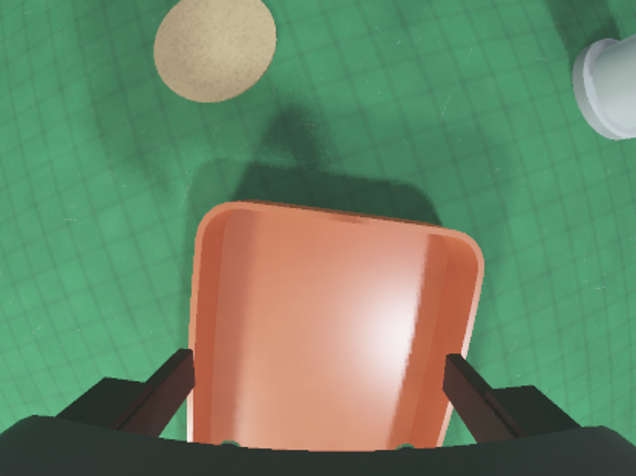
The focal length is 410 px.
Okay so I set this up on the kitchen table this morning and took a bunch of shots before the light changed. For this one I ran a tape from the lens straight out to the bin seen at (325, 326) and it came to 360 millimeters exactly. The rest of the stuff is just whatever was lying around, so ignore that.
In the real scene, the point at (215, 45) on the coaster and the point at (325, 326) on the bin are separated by 271 millimeters, point to point.
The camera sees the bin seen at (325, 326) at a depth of 360 millimeters.
